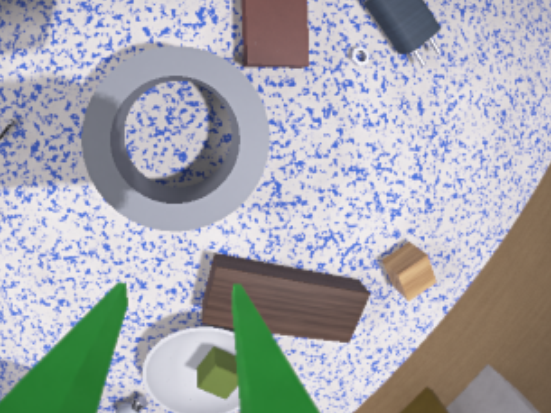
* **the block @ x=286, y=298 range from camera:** 0.281 m
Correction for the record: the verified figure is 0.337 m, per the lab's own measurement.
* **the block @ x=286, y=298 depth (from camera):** 0.337 m
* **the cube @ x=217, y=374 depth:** 0.334 m
